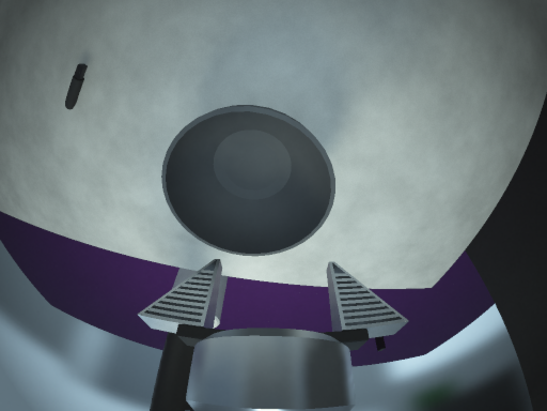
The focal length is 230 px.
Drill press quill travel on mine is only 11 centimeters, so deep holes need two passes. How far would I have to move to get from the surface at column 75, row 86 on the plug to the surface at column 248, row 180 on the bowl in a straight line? Close to 17.9 centimeters.
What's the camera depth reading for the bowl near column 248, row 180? Around 18.9 centimeters.
